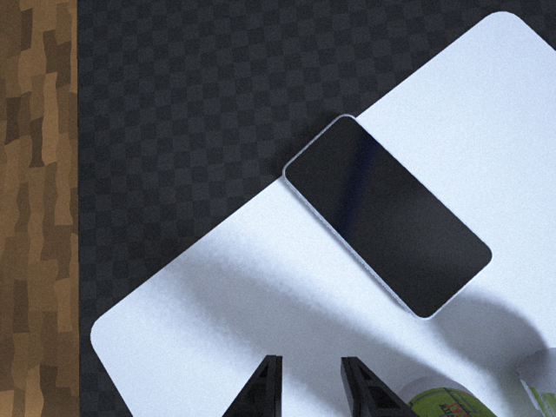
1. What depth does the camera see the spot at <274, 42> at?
233 millimetres
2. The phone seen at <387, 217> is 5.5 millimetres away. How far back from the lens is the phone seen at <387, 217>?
Roughly 199 millimetres. The 5.5 millimetres figure must have the wrong number or unit.
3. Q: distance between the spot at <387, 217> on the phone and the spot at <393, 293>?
53 millimetres
